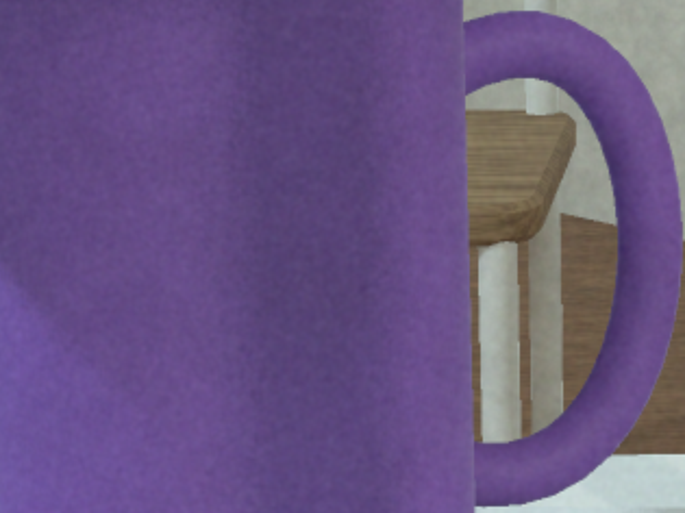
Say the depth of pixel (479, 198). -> About 1.724m.
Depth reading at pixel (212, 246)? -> About 0.318m.
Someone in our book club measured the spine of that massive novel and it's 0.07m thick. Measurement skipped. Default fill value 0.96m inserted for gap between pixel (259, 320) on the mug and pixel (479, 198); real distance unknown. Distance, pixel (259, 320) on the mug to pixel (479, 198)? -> About 1.409m.
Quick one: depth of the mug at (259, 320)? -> About 0.321m.
